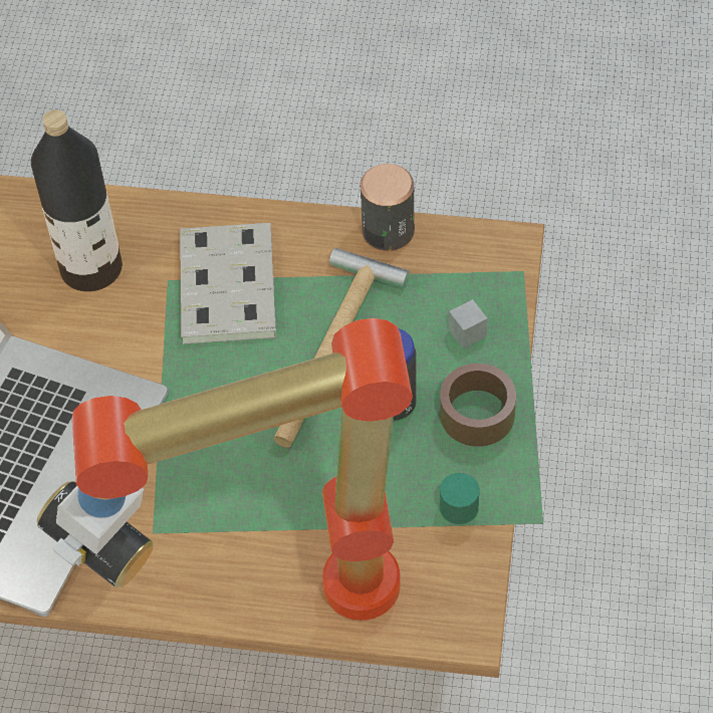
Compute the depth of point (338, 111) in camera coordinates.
3.65 m
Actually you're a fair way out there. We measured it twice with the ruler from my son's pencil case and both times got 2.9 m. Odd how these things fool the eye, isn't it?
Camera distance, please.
2.9 m
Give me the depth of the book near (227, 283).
2.03 m
